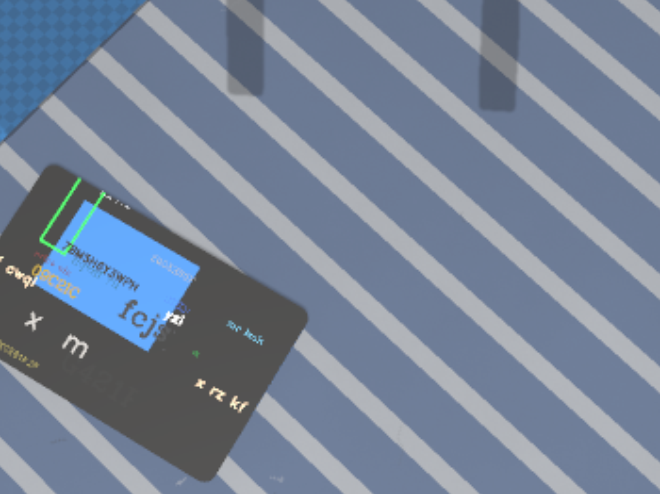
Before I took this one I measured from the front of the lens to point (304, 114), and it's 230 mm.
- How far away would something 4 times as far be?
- Going by the figure you gave, it's 920 mm.
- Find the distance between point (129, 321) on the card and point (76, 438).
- Straight line: 29 mm.
